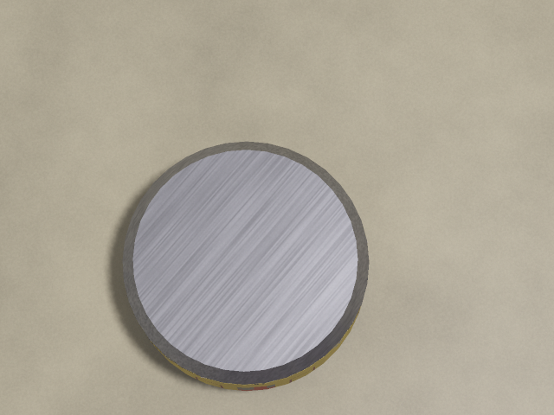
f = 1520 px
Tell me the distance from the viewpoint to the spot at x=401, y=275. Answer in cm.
55.4 cm
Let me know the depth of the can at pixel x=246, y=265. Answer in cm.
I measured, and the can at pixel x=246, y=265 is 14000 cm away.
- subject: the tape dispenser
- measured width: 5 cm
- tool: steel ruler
About 52 cm, going by the photo. Is 14000 cm a typo?
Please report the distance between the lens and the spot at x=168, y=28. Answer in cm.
57.4 cm
